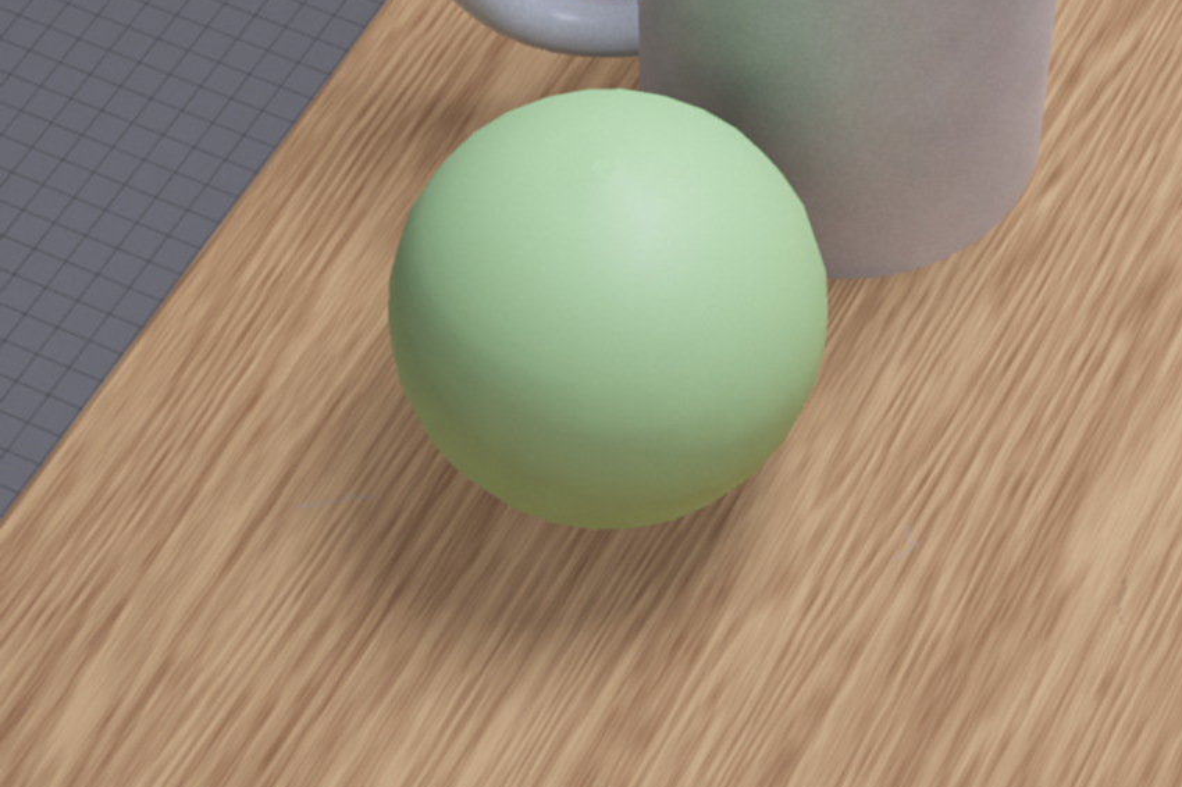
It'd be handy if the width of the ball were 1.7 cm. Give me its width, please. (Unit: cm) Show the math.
Distance from the camera ≈ 54.1 cm
Endpoints: (388, 309), (826, 309)
Apparent span = 826 - 388 = 438 px
Focal length ≈ 3610 px
True span = distance from the camera · apparent span / focal length = 54.1 · 438 / 3610 = 6.6 cm
